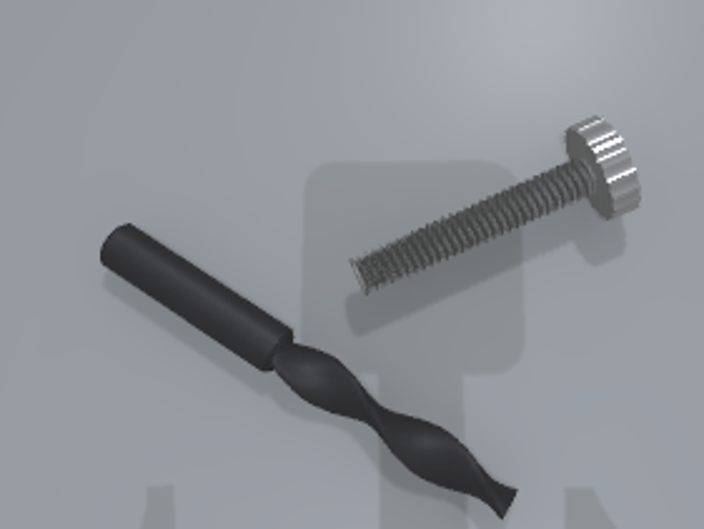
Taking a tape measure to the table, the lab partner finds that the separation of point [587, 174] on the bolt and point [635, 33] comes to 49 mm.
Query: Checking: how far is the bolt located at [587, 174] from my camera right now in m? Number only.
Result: 0.229
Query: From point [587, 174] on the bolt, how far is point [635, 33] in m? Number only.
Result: 0.049
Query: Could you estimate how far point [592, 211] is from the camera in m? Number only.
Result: 0.243
